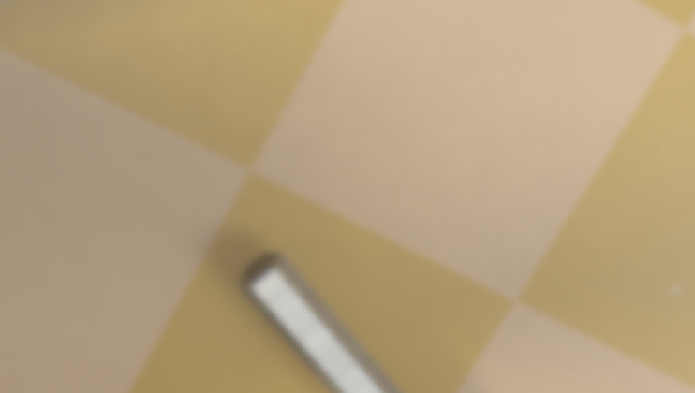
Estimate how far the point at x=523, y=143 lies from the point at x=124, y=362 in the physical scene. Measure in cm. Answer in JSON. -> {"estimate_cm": 4.3}
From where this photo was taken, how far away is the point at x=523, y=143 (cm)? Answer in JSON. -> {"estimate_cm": 11.9}
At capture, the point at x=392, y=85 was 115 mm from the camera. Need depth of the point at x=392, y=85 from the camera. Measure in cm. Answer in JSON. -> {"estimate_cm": 11.5}
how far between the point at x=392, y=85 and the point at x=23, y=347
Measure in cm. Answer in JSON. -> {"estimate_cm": 4.2}
